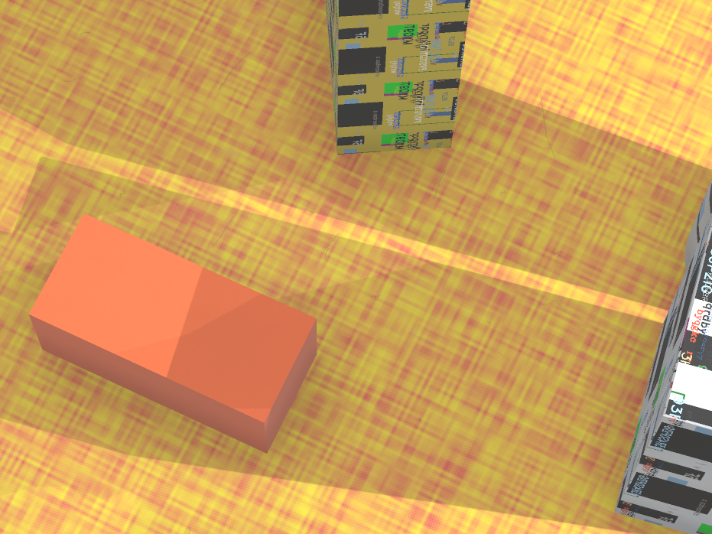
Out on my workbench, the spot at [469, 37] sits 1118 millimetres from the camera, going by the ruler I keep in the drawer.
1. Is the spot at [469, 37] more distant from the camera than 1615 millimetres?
no
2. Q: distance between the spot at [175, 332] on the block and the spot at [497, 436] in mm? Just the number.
156
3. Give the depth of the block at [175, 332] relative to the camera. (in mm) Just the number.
1012
